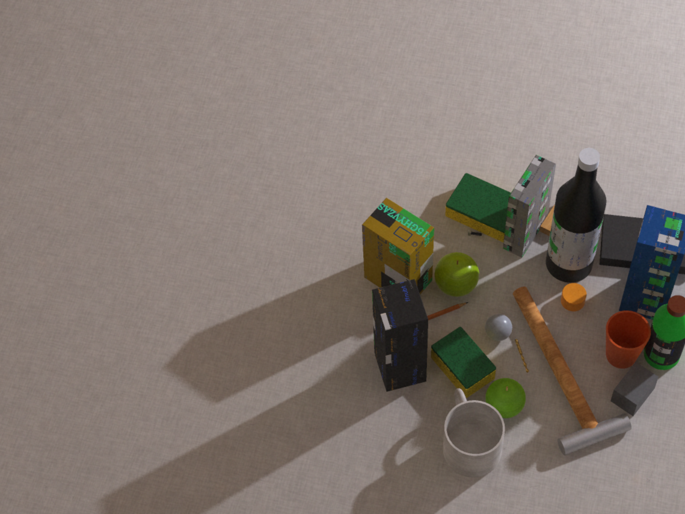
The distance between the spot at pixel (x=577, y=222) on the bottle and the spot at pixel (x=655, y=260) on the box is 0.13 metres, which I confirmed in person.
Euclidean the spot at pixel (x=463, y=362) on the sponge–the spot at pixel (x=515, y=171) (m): 0.39
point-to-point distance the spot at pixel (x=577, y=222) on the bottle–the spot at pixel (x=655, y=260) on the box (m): 0.13
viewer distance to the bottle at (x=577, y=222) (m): 2.18
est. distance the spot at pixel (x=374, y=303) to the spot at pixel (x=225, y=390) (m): 0.31
